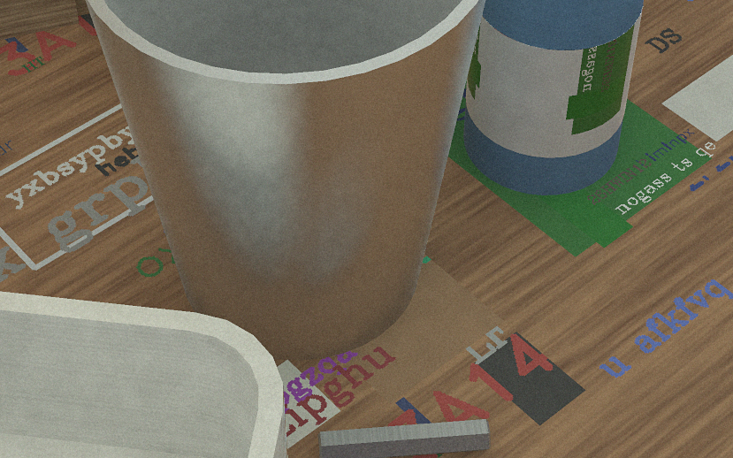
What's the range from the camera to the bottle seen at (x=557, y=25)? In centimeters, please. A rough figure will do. 39 cm
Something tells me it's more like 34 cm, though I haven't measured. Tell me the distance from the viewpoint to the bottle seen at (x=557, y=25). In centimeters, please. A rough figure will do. 39 cm
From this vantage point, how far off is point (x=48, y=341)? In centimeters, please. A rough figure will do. 35 cm
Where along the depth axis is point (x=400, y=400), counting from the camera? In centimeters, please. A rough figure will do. 39 cm
